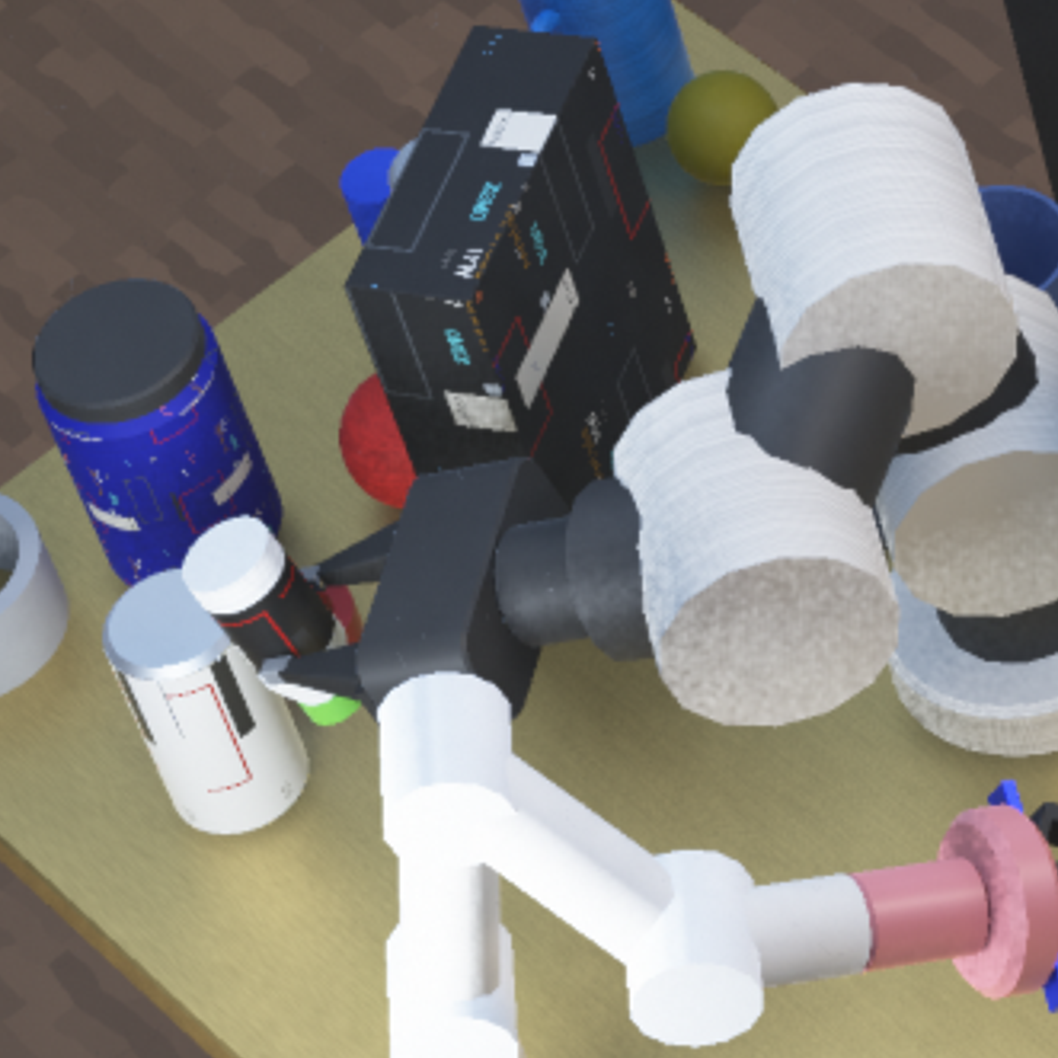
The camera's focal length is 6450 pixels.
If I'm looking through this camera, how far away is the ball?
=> 3.15 meters
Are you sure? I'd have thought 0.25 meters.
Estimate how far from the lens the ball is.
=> 3.15 meters
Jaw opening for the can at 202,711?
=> 0.06 meters
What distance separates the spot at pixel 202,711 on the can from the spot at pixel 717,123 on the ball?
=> 0.43 meters
